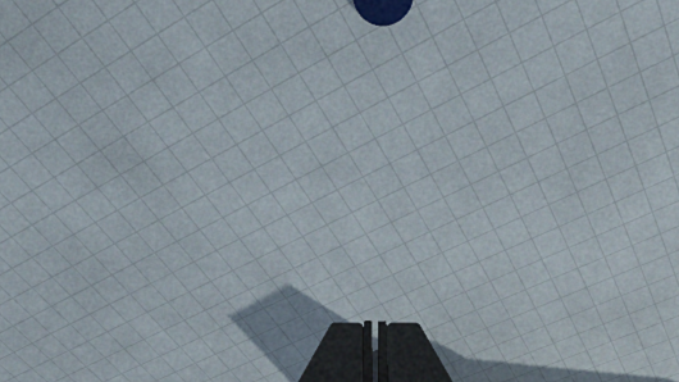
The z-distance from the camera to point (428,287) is 230 millimetres.
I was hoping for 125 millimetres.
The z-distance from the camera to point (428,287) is 230 millimetres.
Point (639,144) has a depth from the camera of 198 millimetres.
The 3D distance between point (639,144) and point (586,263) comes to 53 millimetres.
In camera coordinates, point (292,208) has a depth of 215 millimetres.
